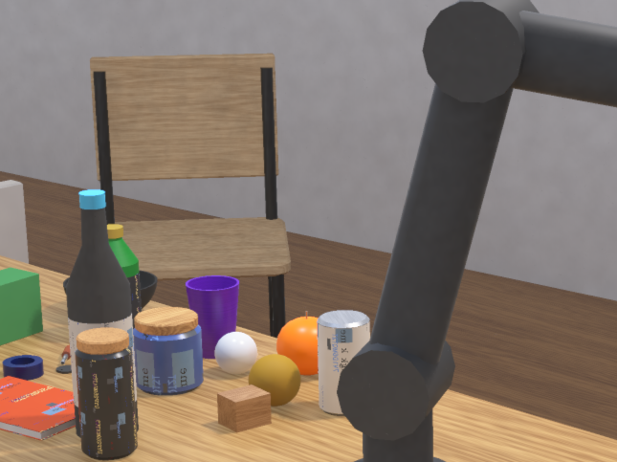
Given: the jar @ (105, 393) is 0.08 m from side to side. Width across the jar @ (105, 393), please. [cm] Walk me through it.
Physical span = 8.0 cm (as stated)
There's nothing to calculate: the width is 8.0 cm.
